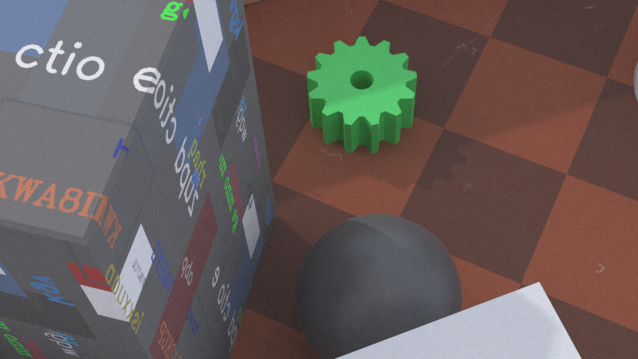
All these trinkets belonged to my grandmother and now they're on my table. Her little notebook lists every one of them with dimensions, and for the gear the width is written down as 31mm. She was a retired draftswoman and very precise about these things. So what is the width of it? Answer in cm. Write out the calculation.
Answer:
Real span ≈ 3.1 cm, as given
So the width is 3.1 cm.
